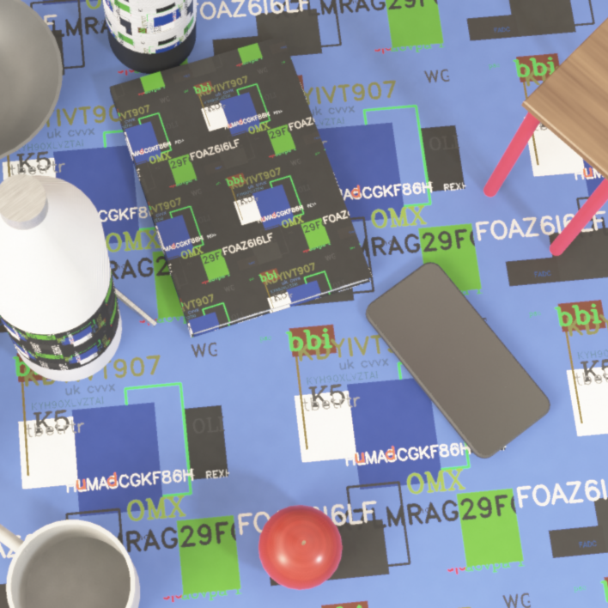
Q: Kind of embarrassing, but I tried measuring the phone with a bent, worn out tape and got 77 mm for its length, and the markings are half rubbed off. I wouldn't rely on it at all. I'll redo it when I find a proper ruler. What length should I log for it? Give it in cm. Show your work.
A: Distance ≈ 110.3 cm
Edge pixels: (397, 283), (518, 435)
Span in pixels = √((518 − 397)² + (435 − 283)²) = 194 px
Focal length ≈ 1380 px
True span = distance × span in pixels ÷ focal length = 110.3 × 194 ÷ 1380 = 15.5 cm
